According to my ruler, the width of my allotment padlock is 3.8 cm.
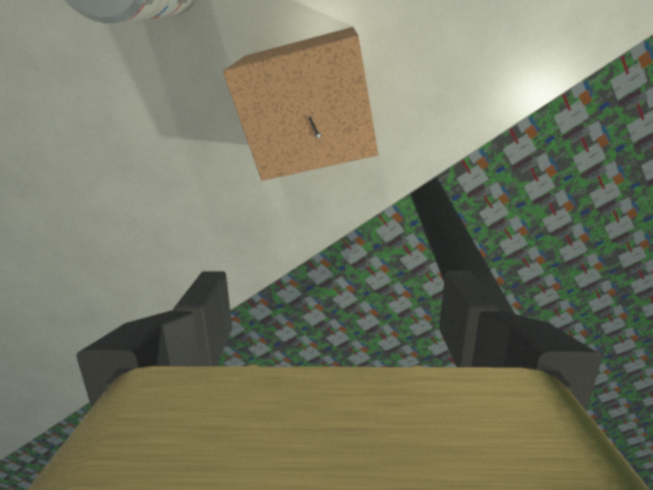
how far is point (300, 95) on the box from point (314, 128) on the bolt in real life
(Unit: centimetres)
2.7 cm
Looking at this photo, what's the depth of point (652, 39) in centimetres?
115.9 cm
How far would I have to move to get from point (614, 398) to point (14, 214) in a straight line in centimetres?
274.2 cm
